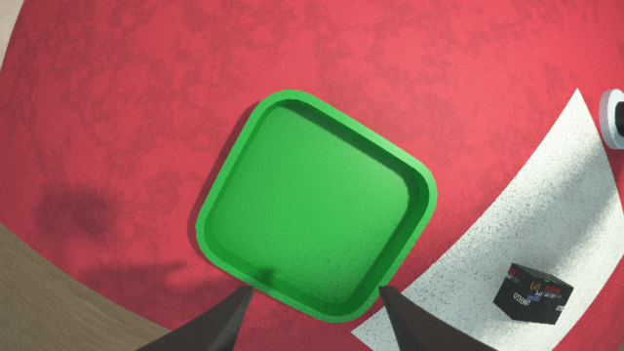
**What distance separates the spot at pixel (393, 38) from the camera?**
~24.8 centimetres

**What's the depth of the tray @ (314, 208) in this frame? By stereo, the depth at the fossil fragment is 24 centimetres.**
~26.1 centimetres

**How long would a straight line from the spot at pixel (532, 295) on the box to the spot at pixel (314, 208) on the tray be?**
~26.3 centimetres

